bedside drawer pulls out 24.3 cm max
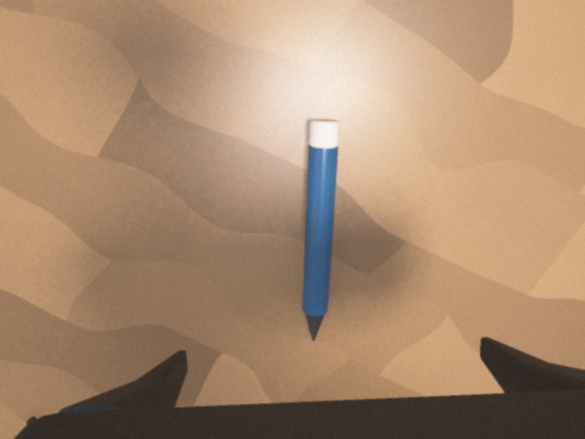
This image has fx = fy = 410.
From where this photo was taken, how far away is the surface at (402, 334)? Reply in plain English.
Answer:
The range from the camera to the surface at (402, 334) is 26.3 cm.
